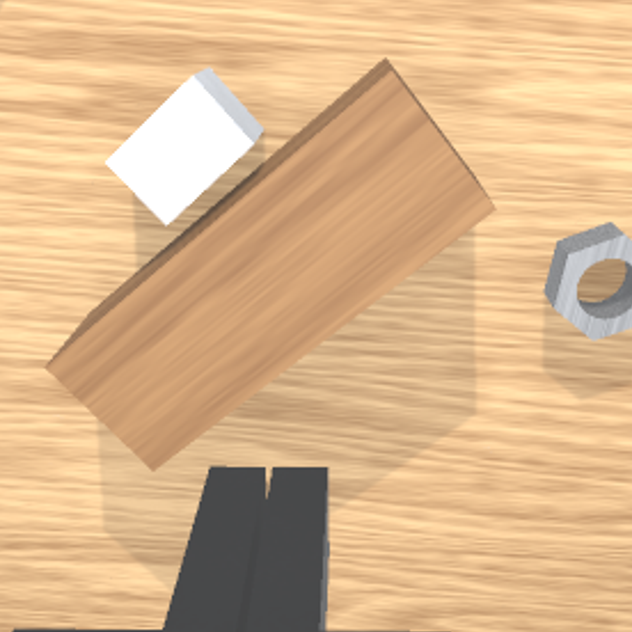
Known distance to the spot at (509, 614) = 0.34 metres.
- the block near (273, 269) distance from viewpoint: 0.24 metres
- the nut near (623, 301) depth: 0.28 metres
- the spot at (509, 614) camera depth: 0.34 metres
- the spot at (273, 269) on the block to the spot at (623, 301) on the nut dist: 0.12 metres
